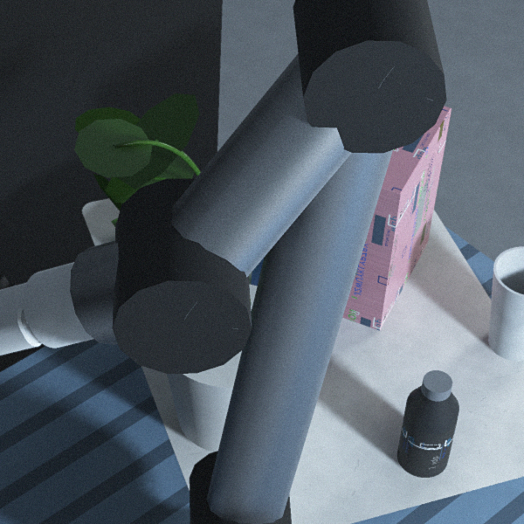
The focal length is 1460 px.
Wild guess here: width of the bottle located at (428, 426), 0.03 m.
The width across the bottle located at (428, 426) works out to 0.05 m.
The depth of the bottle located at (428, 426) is 1.47 m.
